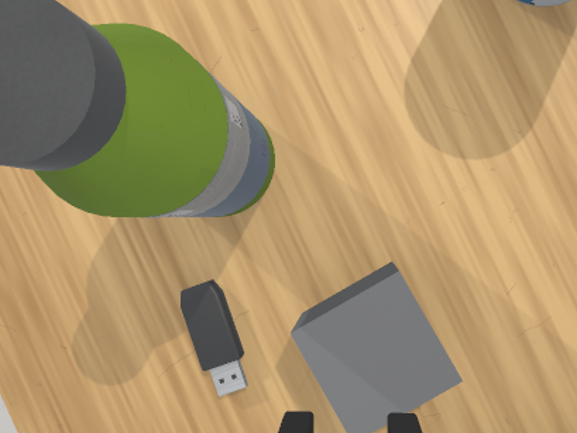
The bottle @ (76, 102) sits 4 inches from the camera.
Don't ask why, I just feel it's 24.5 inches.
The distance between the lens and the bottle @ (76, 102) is 4 inches.
